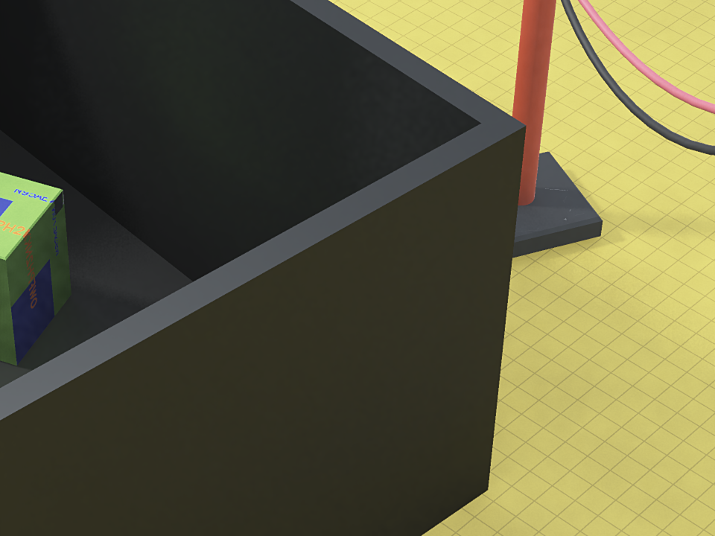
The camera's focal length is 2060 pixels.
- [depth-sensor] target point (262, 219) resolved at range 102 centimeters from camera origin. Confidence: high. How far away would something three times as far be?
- 306 centimeters
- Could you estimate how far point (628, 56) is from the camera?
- ~98 centimeters
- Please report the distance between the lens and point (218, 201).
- ~104.5 centimeters
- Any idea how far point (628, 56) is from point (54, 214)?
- ~29.8 centimeters
